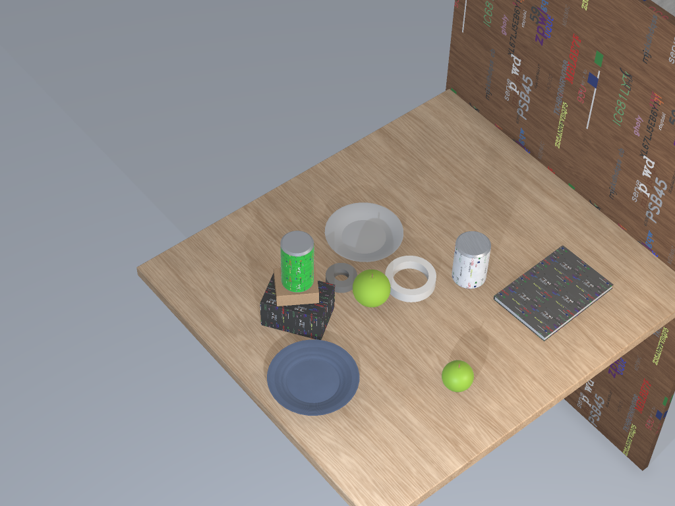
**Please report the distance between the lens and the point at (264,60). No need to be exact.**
15 feet.

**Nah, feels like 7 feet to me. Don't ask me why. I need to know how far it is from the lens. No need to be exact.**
15 feet.

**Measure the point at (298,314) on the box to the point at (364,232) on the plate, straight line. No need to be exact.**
1 foot.

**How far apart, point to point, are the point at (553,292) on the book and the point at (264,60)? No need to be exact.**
6 feet.

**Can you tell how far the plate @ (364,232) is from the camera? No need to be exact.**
10 feet.

